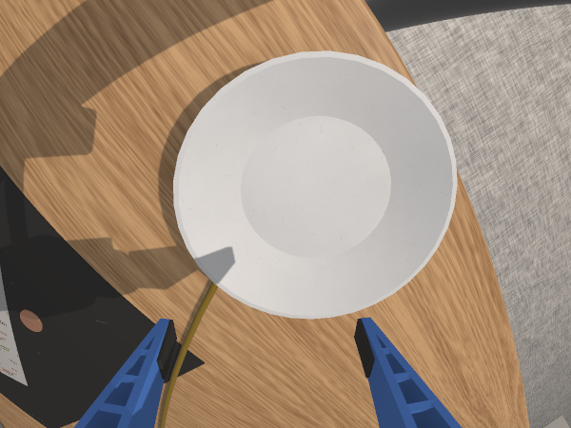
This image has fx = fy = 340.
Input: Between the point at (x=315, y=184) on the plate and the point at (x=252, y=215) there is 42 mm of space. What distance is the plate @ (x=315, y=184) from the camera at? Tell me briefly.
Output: 201 mm.
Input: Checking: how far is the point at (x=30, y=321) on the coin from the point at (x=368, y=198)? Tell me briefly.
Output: 309 mm
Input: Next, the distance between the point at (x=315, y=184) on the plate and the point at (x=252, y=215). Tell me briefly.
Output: 42 mm, going by the figure you gave.
